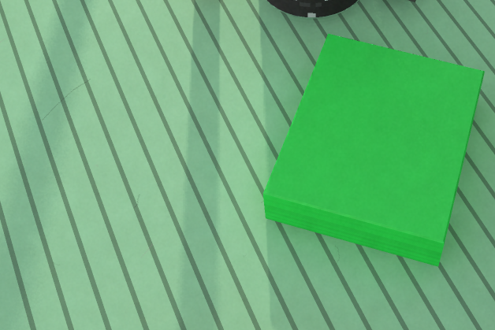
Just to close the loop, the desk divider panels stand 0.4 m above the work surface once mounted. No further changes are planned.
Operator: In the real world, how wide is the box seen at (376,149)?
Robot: 0.084 m
